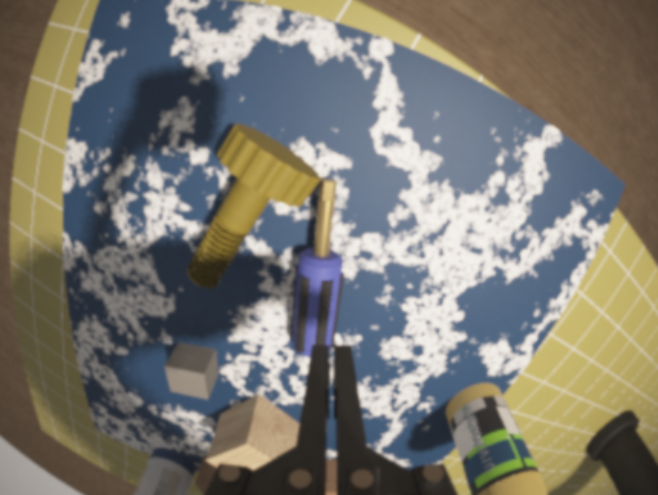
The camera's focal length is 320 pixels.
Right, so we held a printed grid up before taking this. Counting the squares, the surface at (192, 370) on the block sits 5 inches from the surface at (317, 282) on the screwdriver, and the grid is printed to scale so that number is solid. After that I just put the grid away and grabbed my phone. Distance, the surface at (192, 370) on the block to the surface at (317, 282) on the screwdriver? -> 5 inches
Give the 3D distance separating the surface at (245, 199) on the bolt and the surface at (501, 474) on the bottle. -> 10.2 inches
